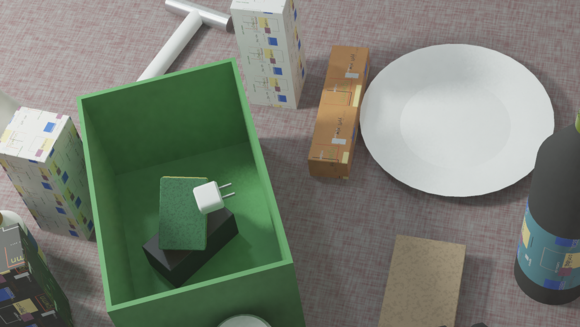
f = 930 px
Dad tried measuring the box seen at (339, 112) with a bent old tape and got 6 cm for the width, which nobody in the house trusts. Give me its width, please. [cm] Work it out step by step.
Depth ≈ 125.6 cm
Endpoints: (319, 107), (359, 115)
Apparent size = sqrt((359 - 319)^2 + (115 - 107)^2) = 41 px
True size = depth * apparent size / focal length = 125.6 * 41 / 930 = 5.5 cm
